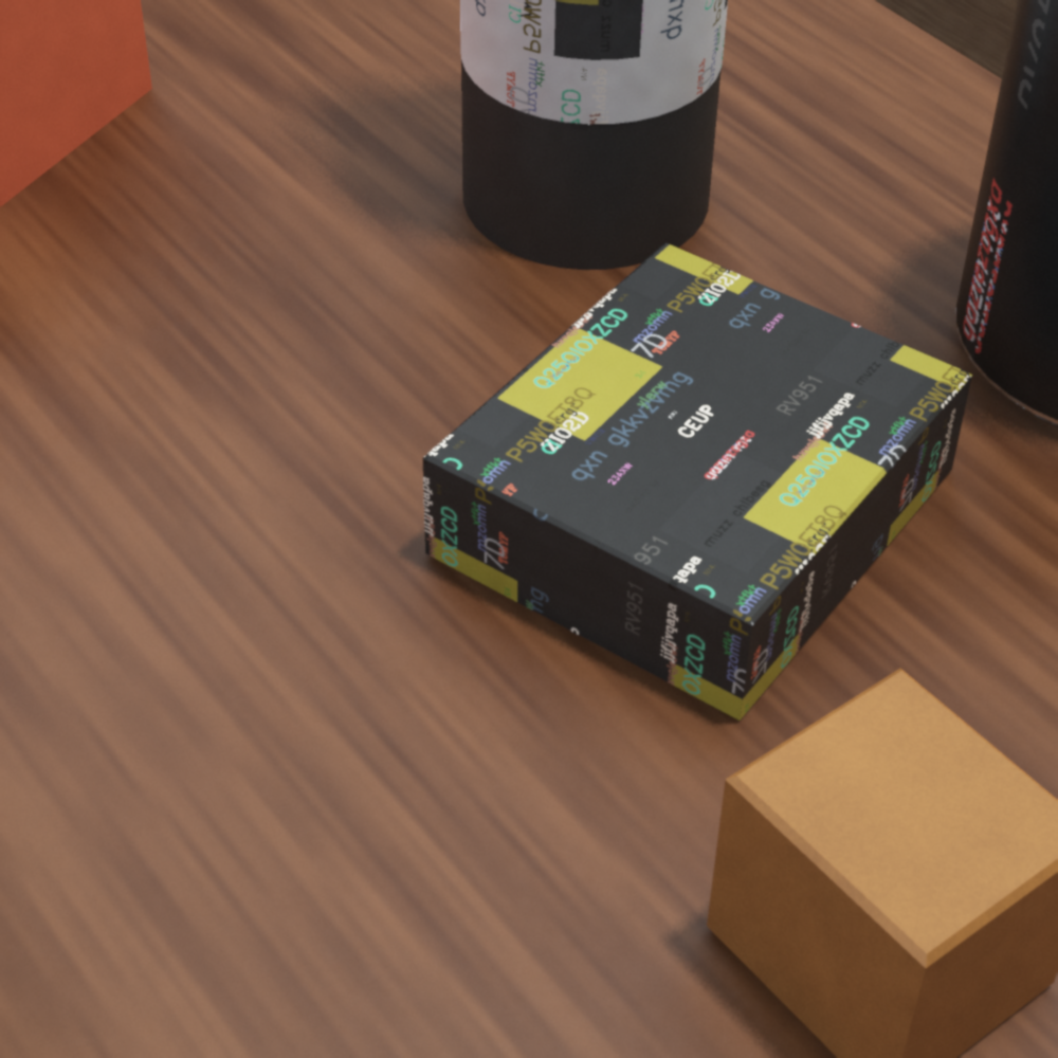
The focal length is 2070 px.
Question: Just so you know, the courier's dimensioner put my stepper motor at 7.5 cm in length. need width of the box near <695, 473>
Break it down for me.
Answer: Distance from the camera ≈ 41.1 cm
Endpoints: (522, 370), (875, 558)
Size in pixels = √((875 − 522)² + (558 − 370)²) = 400 px
True size = distance from the camera × size in pixels / focal length = 41.1 × 400 / 2070 = 7.9 cm
